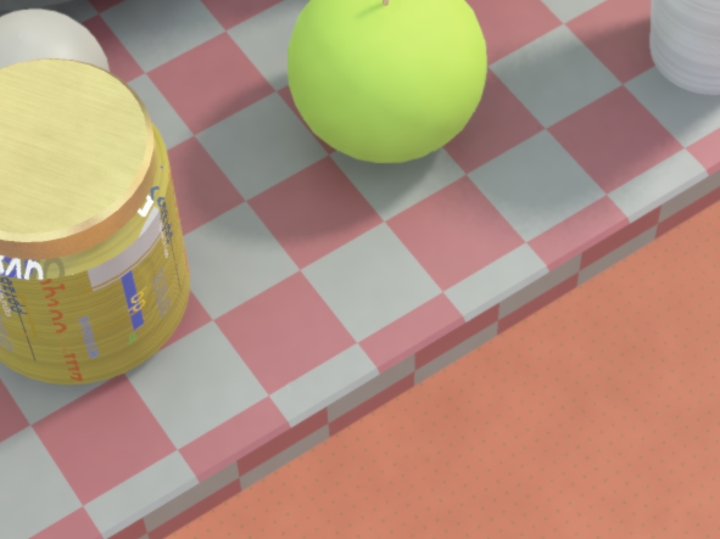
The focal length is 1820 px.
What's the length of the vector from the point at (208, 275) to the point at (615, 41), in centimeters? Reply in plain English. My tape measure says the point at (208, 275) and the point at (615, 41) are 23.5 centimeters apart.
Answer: The answer is 23.5 centimeters.
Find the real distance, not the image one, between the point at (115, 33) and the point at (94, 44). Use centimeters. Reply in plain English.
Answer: Straight line: 7.1 centimeters.
